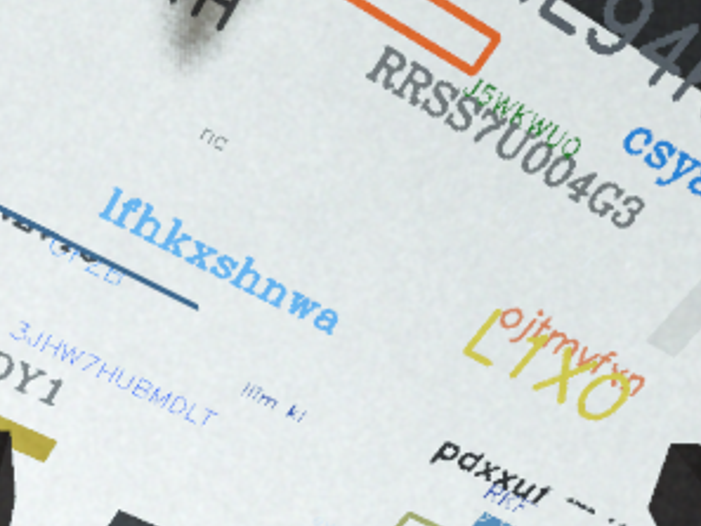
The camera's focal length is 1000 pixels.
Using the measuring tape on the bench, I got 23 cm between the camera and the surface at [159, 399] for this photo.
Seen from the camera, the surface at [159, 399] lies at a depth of 23 cm.
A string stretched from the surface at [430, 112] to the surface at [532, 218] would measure 3 cm.
